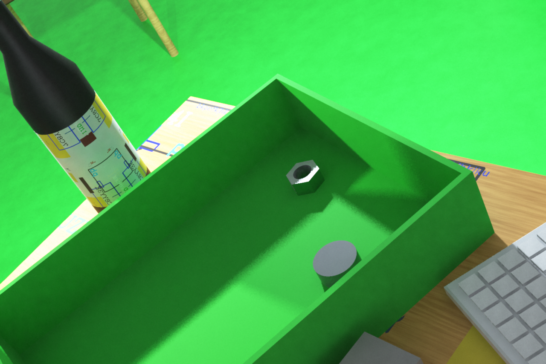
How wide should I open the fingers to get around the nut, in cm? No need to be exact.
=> 3 centimetres
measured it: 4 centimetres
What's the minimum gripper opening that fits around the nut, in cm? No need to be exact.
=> 4 centimetres
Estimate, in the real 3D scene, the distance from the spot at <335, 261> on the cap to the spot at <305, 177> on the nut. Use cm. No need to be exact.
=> 16 centimetres
